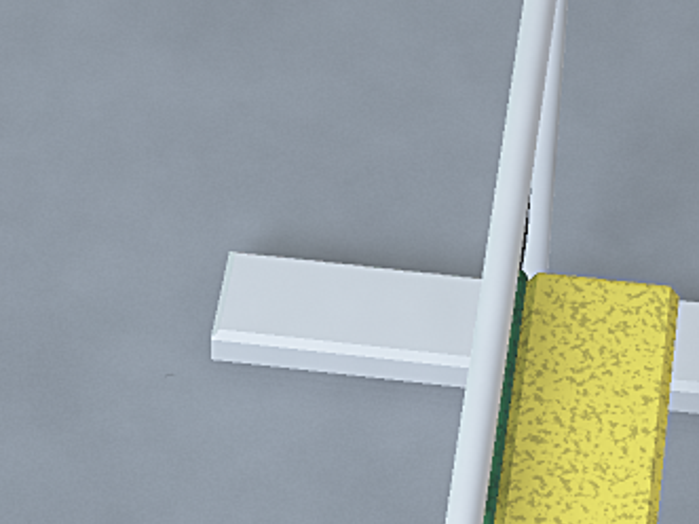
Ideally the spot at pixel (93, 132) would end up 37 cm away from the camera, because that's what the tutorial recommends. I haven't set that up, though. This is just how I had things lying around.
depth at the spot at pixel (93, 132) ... 96.1 cm.
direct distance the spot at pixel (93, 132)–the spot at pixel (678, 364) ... 17.7 cm.
